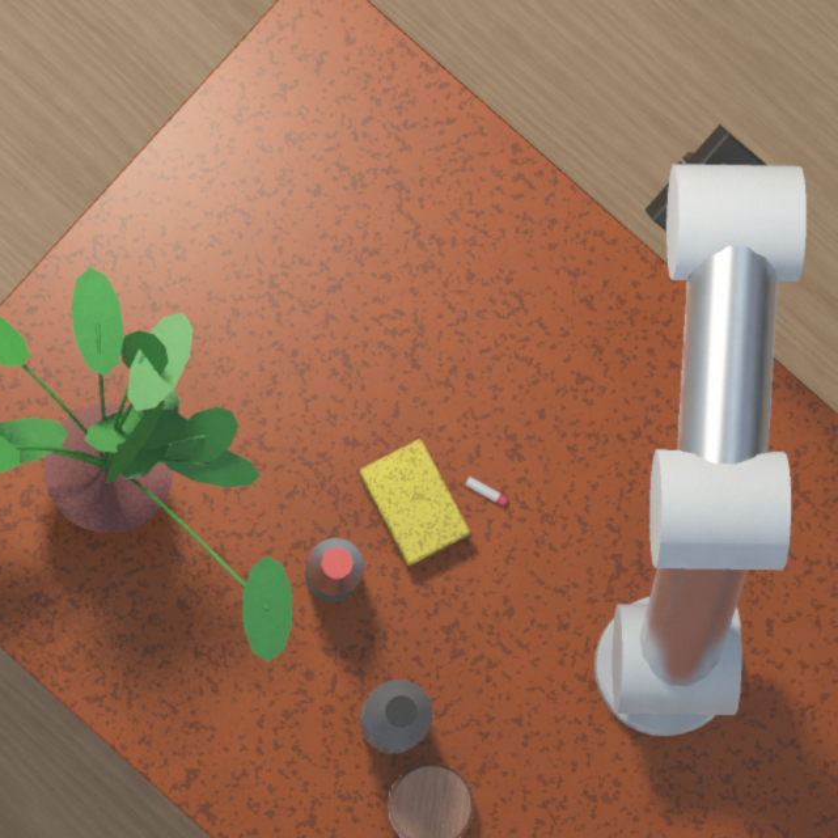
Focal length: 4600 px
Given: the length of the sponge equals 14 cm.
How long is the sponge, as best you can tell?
It's 14 cm long.
